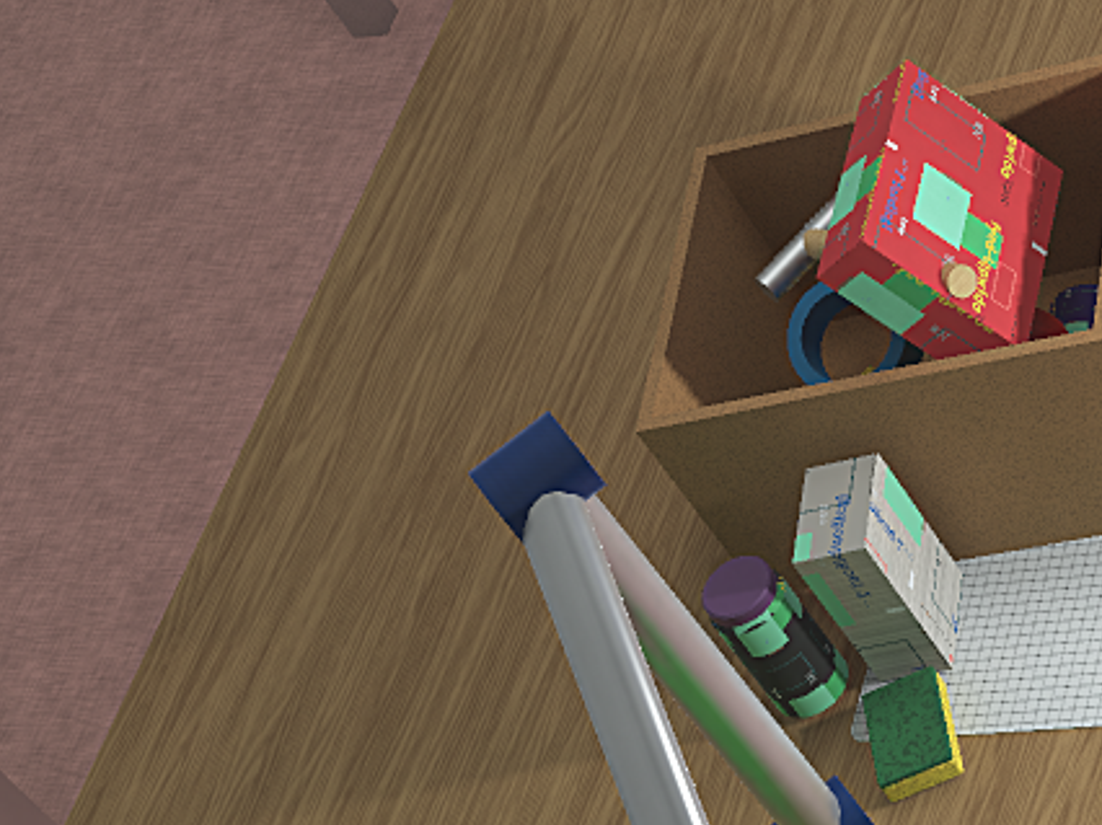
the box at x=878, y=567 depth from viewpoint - 3.11 m
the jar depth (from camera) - 3.17 m
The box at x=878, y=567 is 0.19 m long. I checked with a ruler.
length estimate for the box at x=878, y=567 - 0.19 m
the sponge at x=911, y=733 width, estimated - 0.07 m
